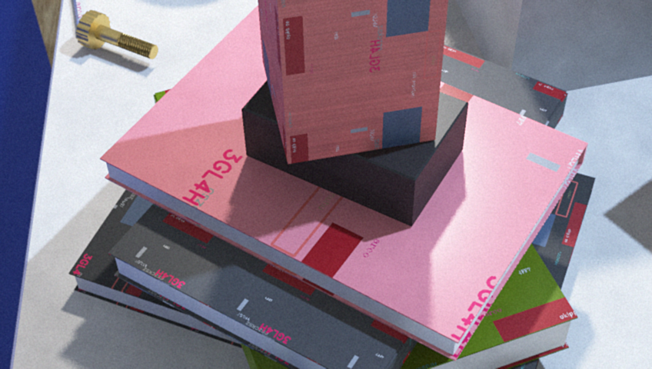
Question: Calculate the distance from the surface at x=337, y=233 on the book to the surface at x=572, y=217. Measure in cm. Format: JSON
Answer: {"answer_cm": 15.2}

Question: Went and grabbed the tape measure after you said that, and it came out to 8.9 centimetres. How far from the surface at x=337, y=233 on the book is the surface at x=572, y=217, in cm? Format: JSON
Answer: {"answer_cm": 8.9}

